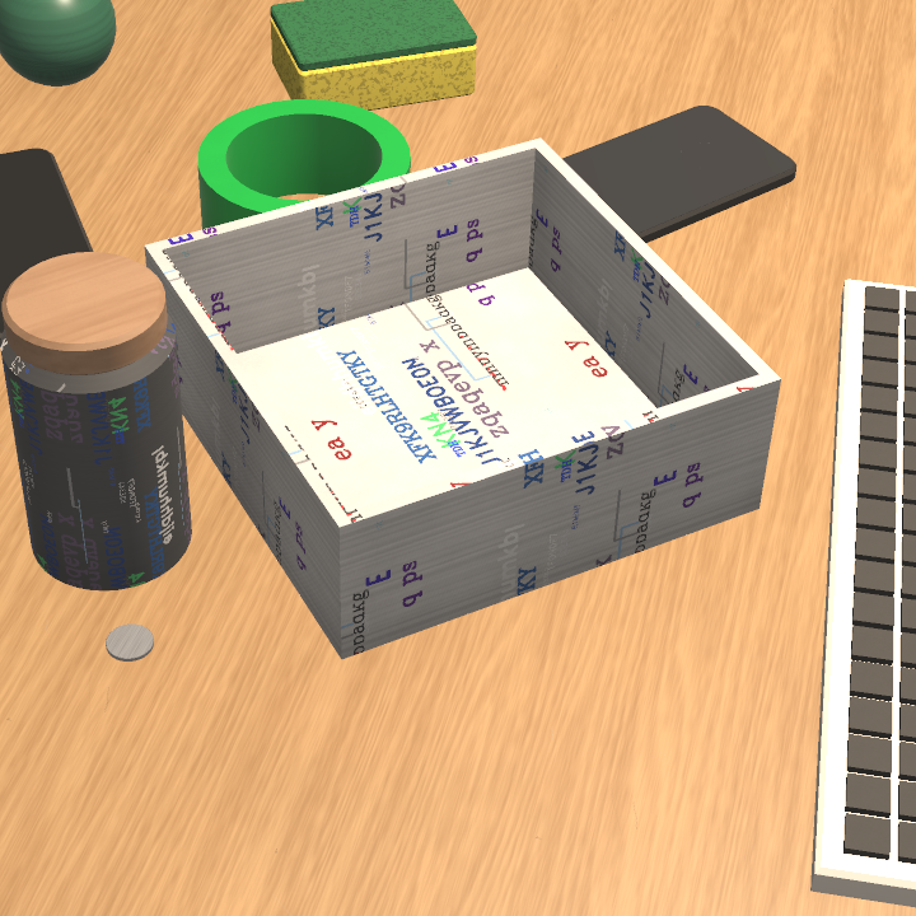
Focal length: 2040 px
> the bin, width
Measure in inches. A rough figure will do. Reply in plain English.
The span of the bin from edge to edge is 9 inches.
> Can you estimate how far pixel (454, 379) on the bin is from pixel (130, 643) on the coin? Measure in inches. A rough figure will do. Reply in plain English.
Pixel (130, 643) on the coin and pixel (454, 379) on the bin are 8 inches apart.
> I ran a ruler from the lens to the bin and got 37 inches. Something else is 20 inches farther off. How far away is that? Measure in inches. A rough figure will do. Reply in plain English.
Going by the figure you gave, it's 57 inches.
